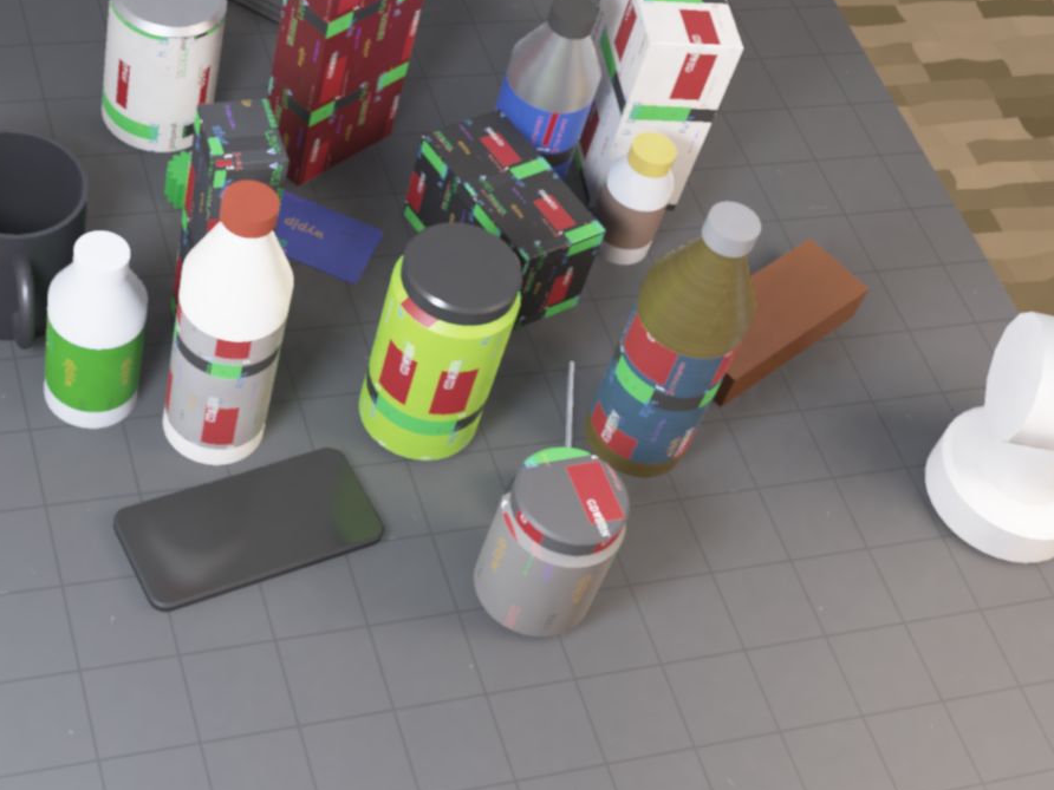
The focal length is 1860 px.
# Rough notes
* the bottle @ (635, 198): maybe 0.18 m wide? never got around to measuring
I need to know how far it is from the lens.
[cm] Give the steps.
Actual span ≈ 4.3 cm
Opposite edges: (603, 185), (663, 210)
Span in pixels = √((663 - 603)² + (210 - 185)²) = 65 px
Distance from the camera = focal length · actual span / span in pixels = 1860 · 4.3 / 65 = 123.0 cm
